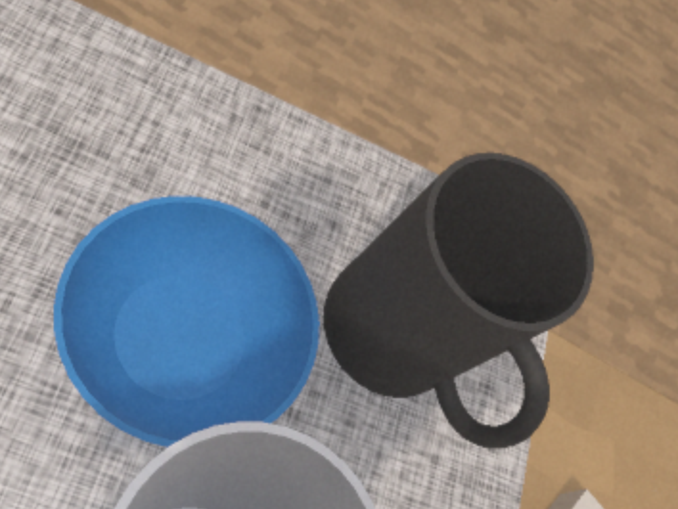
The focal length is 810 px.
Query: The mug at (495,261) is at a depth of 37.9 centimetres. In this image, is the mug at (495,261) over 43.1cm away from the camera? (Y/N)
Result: N
